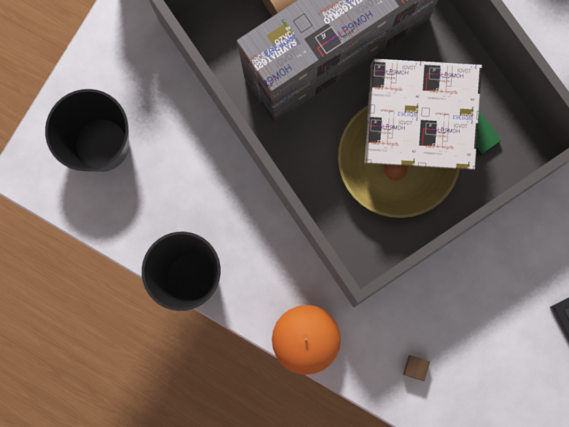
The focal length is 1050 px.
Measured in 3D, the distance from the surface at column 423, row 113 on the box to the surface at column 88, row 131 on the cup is 388 mm.
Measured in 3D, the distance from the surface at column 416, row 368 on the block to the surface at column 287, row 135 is 297 mm.
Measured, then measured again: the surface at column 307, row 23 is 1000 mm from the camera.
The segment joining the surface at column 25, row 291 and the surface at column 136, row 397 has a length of 258 mm.
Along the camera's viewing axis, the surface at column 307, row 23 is 1000 mm out.
